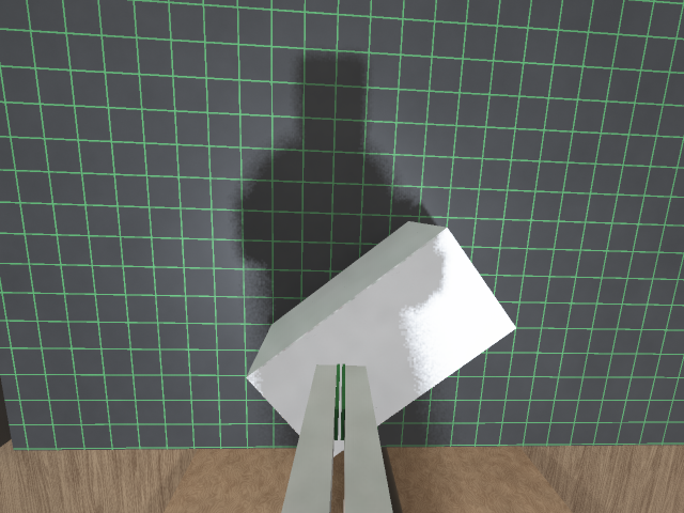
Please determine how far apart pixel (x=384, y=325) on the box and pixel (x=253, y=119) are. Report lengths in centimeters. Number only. 19.3
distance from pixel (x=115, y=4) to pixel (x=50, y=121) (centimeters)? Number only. 10.4
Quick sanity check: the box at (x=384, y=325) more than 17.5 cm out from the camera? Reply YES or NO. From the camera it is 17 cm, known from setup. NO
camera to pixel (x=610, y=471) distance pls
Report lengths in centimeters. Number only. 116.3
